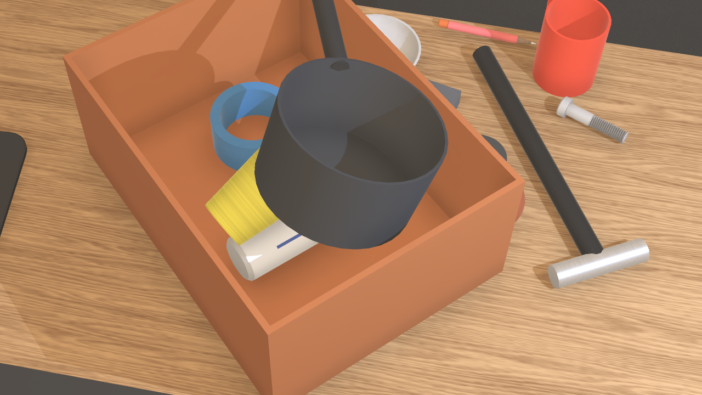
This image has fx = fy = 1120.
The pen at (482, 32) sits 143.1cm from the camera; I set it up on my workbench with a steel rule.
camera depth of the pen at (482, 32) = 143.1cm
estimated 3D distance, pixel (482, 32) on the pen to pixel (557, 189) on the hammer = 26.5cm
